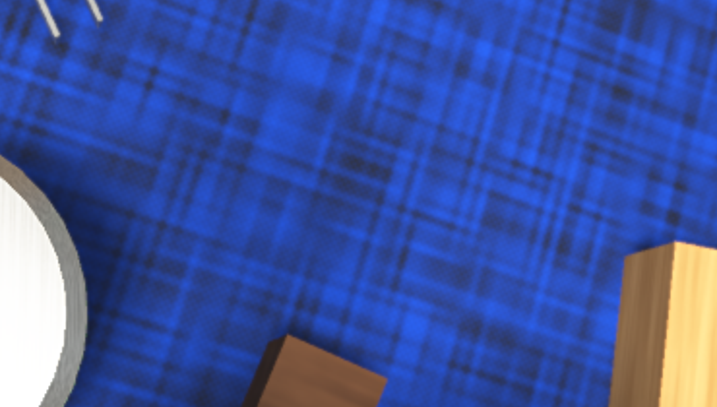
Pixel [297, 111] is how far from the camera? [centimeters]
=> around 35.6cm
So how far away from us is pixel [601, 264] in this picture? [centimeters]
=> around 37.1cm
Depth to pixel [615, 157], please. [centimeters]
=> around 37.9cm
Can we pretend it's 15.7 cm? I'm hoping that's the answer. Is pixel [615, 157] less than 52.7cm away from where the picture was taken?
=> yes
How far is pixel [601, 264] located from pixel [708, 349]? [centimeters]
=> around 4.6cm
